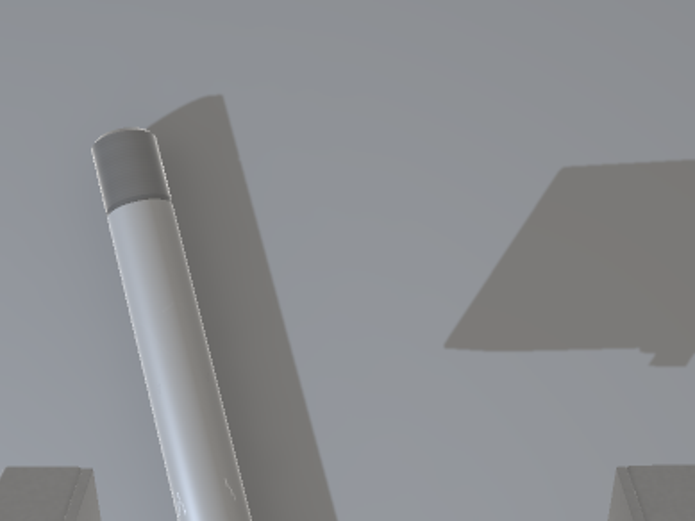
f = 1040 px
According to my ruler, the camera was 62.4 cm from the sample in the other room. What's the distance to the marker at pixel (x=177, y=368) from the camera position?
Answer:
17.5 cm.
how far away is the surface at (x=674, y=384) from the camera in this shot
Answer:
17.9 cm.
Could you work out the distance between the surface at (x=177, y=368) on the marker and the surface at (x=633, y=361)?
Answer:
7.9 cm.
